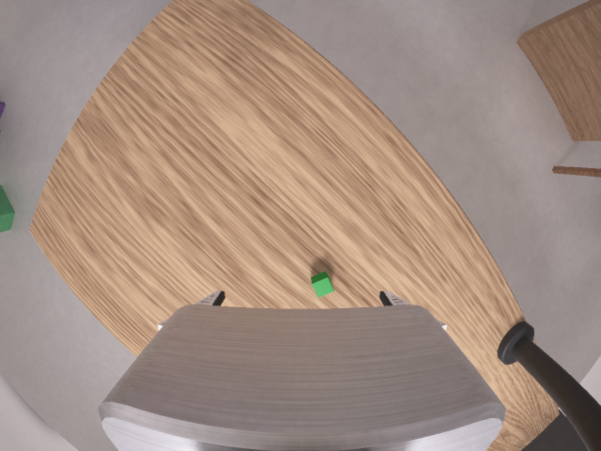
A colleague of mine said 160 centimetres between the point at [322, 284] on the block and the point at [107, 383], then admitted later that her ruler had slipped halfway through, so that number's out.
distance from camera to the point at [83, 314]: 125.2 centimetres
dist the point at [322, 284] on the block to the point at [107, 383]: 216.9 centimetres
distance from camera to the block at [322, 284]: 29.9 centimetres
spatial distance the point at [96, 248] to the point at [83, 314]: 157.4 centimetres
